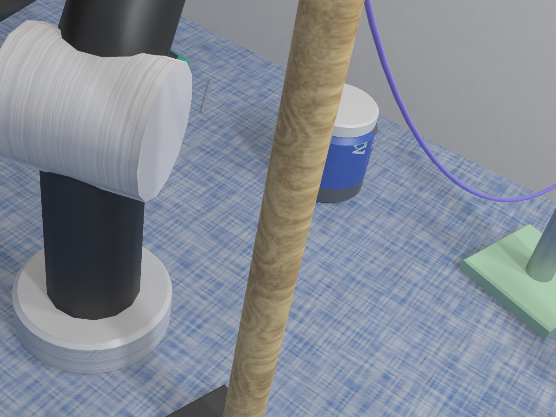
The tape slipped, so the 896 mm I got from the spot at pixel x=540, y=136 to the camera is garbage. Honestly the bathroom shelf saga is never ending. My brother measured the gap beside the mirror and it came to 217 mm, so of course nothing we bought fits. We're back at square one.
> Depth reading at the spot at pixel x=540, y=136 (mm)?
1094
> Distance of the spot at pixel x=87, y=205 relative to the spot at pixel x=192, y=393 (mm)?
173
